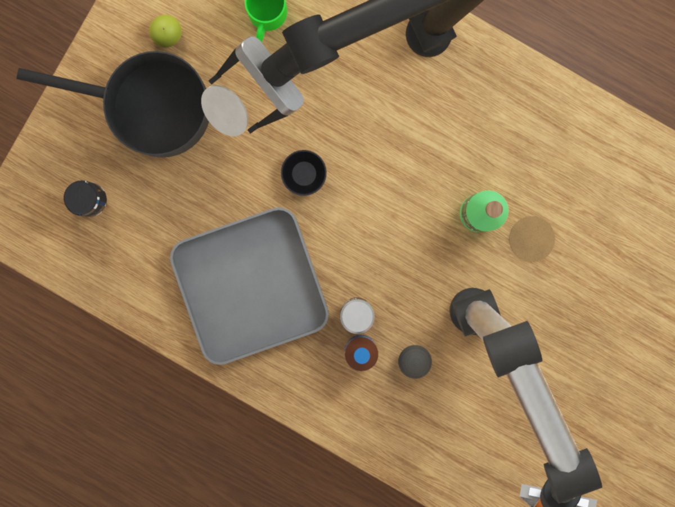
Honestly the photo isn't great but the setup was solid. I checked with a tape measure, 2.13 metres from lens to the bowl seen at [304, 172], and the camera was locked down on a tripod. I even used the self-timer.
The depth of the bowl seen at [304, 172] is 2.13 metres.
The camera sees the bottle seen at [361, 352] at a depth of 2.04 metres.
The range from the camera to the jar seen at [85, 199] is 2.05 metres.
